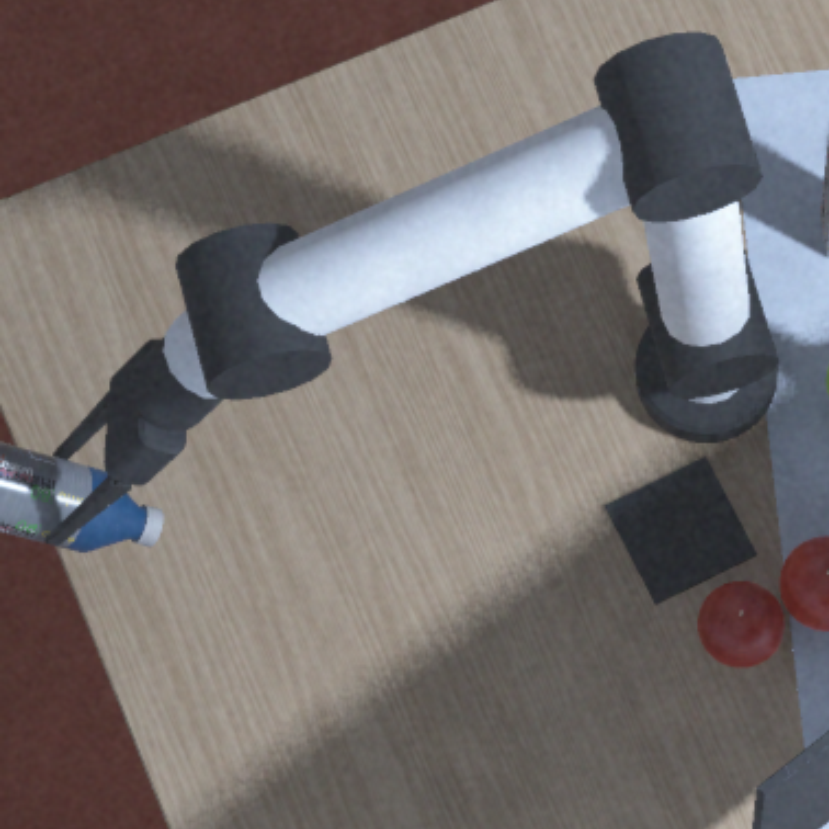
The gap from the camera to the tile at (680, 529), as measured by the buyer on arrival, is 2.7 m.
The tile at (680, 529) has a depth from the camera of 2.7 m.
